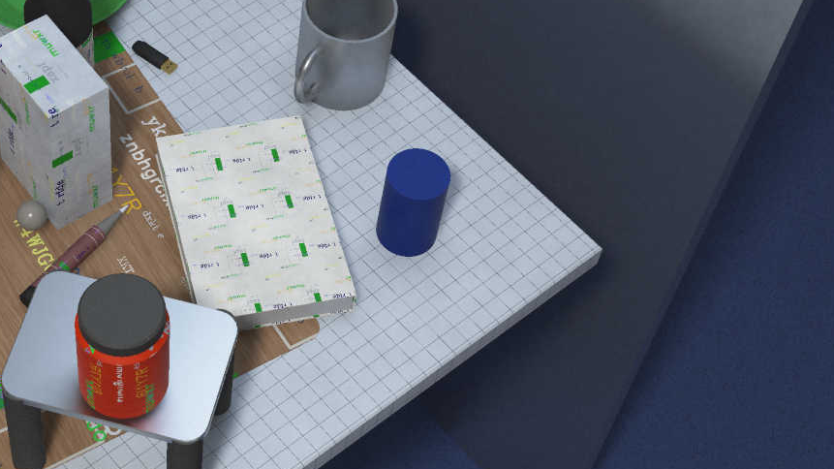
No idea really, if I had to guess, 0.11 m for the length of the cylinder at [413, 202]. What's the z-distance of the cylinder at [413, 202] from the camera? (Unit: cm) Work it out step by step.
True size ≈ 10.1 cm
Opposite edges: (399, 255), (424, 149)
Size in the image = √((424 − 399)² + (255 − 149)²) = 109 px
Focal length ≈ 1700 px
Depth = focal length × true size ÷ size in the image = 1700 × 10.1 ÷ 109 = 157.5 cm
